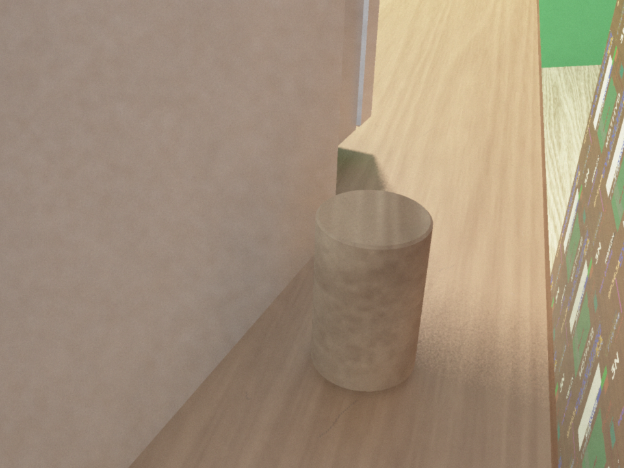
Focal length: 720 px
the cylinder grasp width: 3 centimeters
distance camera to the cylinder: 17 centimeters
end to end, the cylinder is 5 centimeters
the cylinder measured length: 5 centimeters
